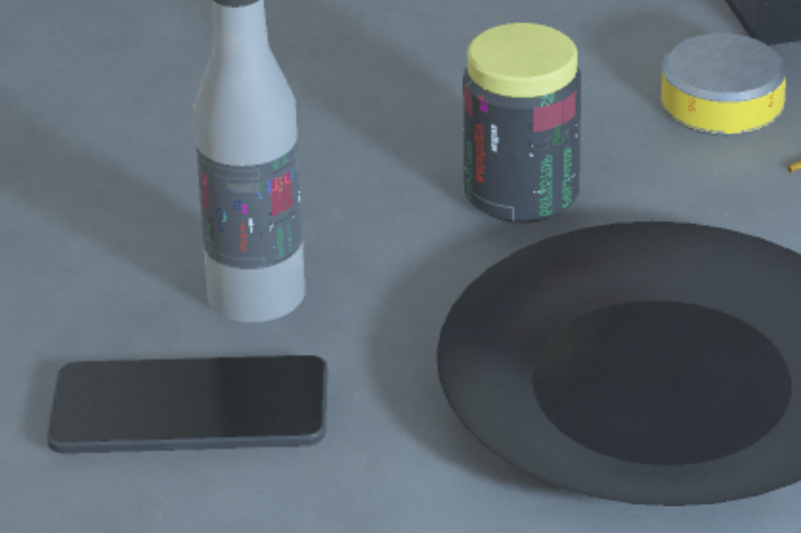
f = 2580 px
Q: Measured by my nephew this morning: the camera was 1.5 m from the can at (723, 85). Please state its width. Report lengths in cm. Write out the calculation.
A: Distance from the camera ~ 150.0 cm, as given
Opposite edges: (662, 84), (784, 84)
Size in pixels = 784 - 662 = 122 px
True size = distance from the camera * size in pixels / focal length = 150.0 * 122 / 2580 = 7.1 cm
